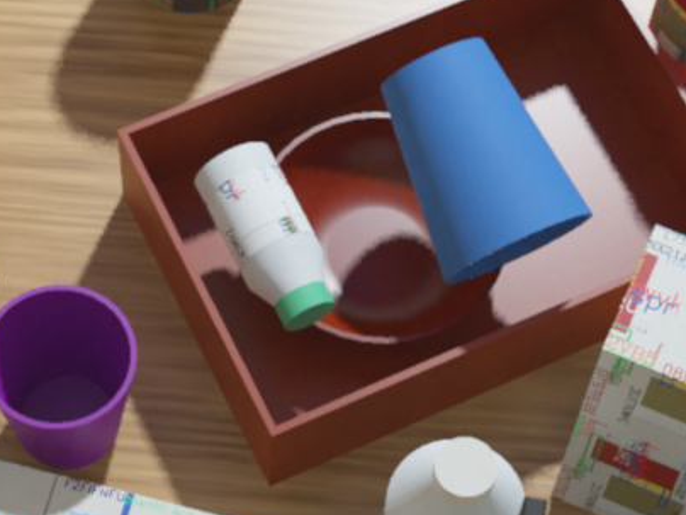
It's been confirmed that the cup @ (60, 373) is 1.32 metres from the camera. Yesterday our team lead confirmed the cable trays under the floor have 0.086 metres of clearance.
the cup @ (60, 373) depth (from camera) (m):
1.32
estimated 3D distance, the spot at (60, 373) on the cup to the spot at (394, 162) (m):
0.229
